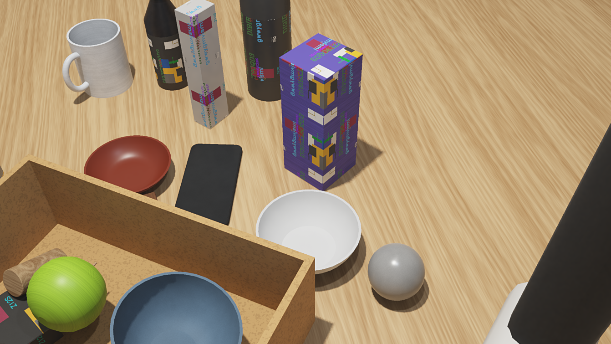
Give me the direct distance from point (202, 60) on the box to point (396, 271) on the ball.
41 centimeters.

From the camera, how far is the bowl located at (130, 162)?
88.8 centimeters.

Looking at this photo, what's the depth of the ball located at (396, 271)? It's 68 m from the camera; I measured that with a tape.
68 m can't be right. It looks like about 67.8 centimeters.

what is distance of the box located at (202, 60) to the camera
86.2 centimeters.

